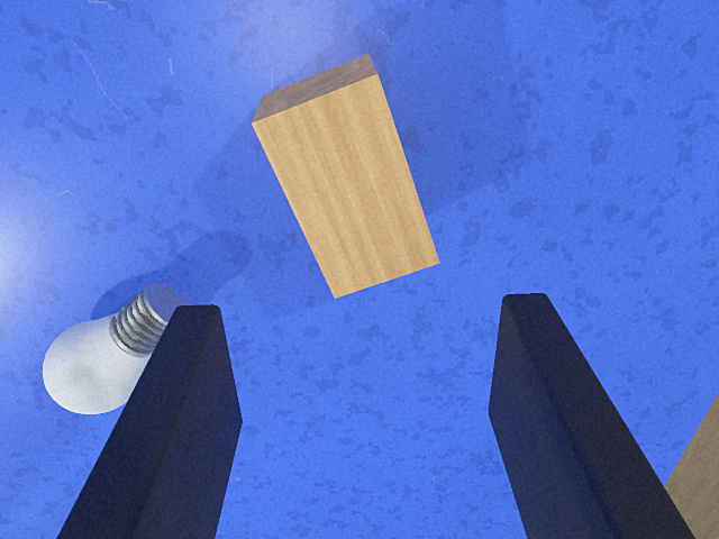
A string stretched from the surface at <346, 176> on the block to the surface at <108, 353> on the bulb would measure 9 cm.
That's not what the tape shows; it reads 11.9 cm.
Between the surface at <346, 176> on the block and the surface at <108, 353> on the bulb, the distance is 11.9 cm.
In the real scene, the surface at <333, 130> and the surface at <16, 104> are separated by 11.8 cm, point to point.
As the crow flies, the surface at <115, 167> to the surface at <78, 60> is 3.9 cm.
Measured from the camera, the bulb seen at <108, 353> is 20.3 cm away.
